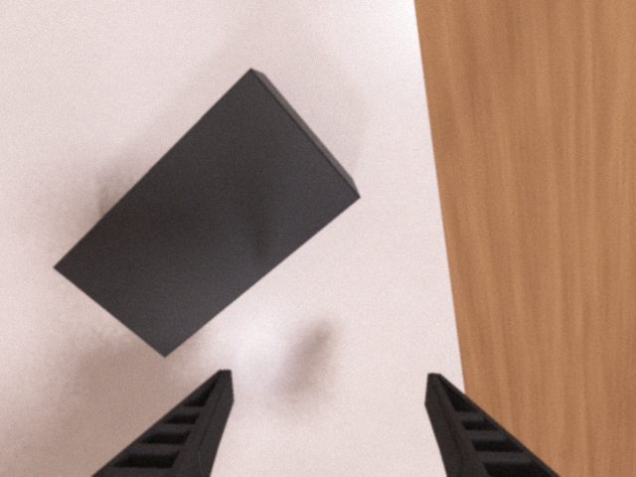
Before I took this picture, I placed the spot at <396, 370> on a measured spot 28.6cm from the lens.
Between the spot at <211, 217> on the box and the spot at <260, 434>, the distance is 21cm.
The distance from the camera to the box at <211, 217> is 19.1cm.
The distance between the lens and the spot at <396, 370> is 28.6cm.
